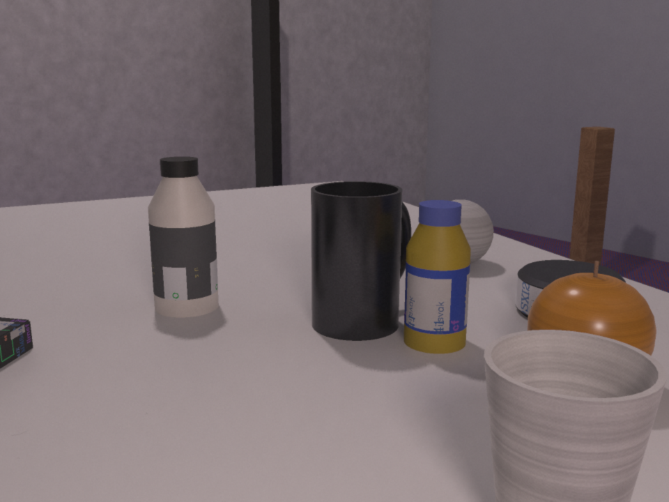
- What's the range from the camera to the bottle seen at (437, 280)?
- 496 mm
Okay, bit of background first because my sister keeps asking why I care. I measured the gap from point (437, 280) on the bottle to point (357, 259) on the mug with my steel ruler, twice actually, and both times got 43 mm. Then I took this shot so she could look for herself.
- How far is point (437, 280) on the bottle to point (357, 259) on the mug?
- 43 mm
